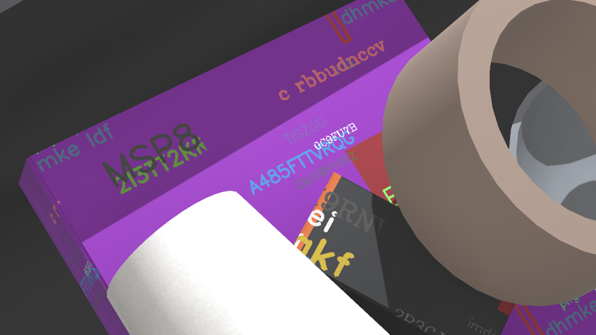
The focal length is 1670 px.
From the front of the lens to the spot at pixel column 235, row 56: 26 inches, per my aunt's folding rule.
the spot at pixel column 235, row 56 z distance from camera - 26 inches
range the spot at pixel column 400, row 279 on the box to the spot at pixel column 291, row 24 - 7.4 inches
